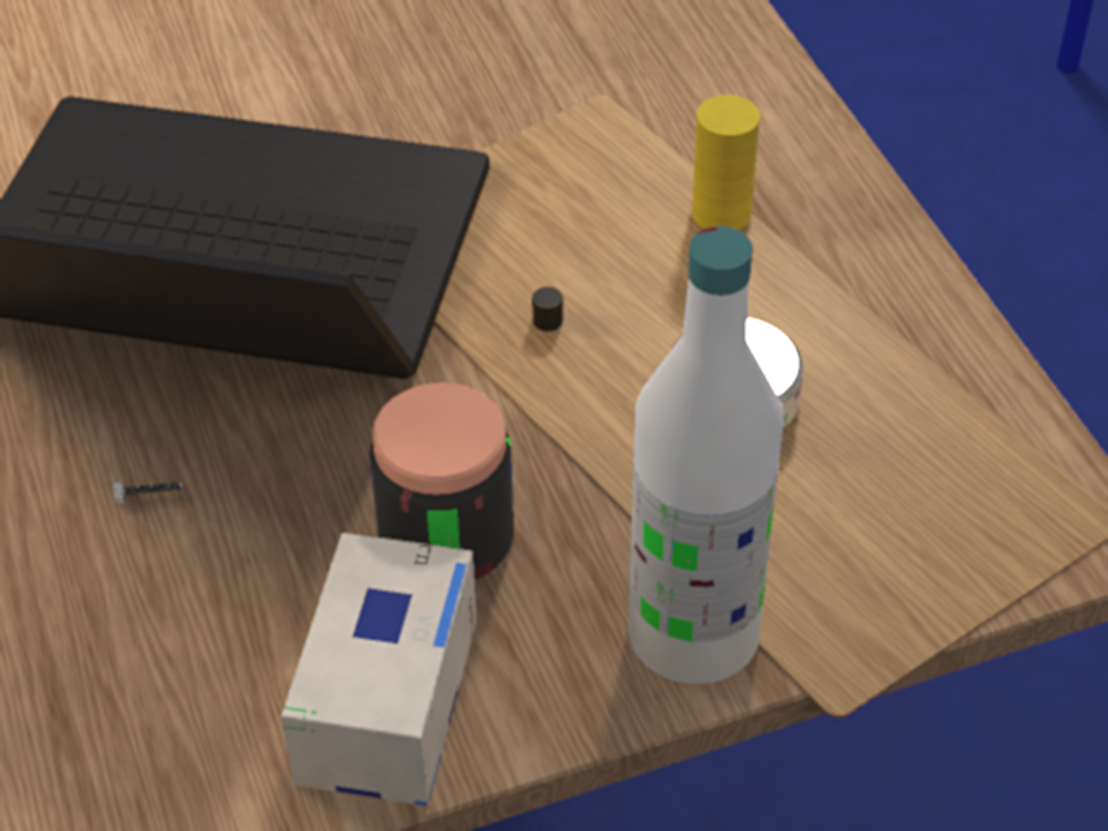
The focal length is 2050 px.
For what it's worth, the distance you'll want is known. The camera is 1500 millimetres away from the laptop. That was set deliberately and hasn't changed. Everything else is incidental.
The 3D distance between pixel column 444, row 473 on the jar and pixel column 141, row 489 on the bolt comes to 236 millimetres.
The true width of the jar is 84 millimetres.
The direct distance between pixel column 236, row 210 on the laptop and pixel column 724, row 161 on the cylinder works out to 358 millimetres.
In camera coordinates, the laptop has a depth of 1500 millimetres.
